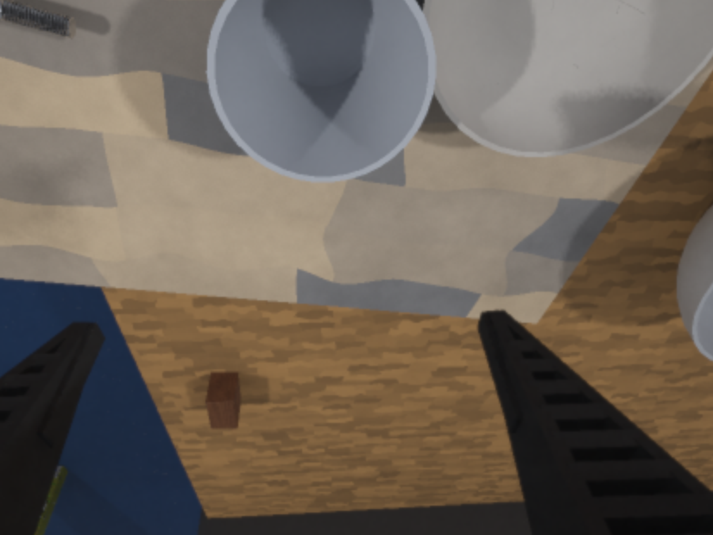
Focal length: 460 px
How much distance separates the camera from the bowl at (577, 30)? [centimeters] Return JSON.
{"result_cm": 25.3}
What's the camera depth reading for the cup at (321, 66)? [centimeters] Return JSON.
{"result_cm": 25.4}
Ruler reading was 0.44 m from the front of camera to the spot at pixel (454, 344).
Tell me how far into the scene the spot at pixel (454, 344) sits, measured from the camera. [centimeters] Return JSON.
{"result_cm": 44}
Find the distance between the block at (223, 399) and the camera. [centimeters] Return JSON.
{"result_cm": 42}
